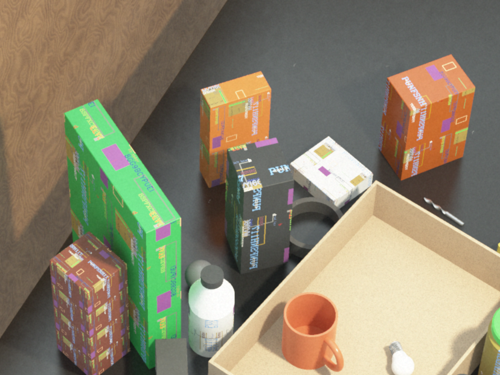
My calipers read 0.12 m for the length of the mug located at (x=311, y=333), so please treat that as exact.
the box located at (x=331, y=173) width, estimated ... 0.11 m.
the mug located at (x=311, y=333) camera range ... 3.14 m.
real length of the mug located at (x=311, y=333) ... 0.12 m.
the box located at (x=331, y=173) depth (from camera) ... 3.31 m.
